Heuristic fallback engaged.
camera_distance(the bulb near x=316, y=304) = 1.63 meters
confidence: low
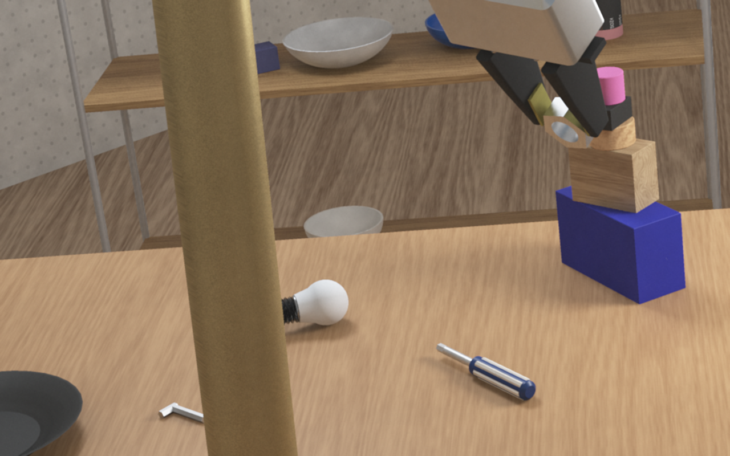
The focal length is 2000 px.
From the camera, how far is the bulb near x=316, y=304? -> The depth at the bulb near x=316, y=304 is 1.81 meters.
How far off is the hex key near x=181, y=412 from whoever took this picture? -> The hex key near x=181, y=412 sits 1.7 meters from the camera.
